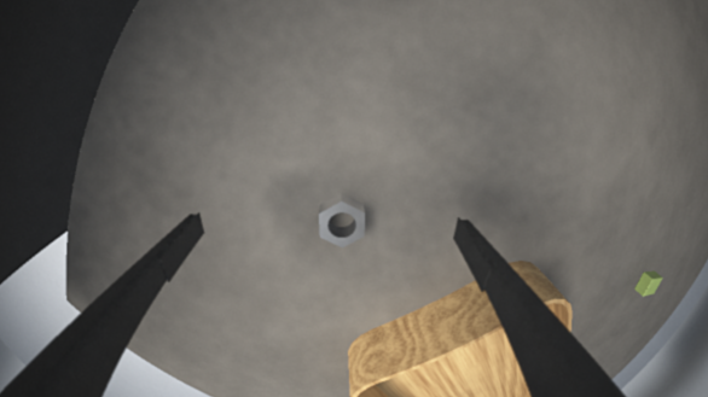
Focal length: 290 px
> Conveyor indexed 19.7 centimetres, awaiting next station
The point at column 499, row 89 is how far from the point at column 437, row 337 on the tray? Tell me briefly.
I'd say 16.4 centimetres.
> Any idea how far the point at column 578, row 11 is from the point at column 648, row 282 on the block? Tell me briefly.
Close to 33.3 centimetres.
